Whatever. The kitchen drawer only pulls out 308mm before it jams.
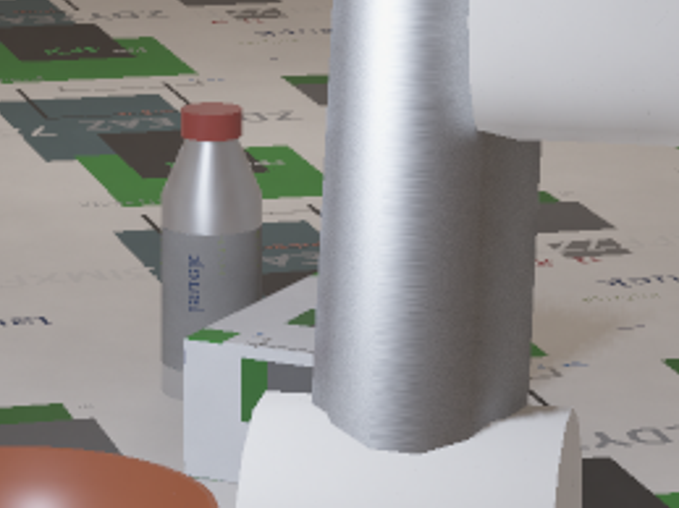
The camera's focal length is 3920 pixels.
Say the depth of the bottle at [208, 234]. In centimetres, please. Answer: 188
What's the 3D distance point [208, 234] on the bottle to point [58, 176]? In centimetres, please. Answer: 51
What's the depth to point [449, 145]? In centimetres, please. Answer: 137
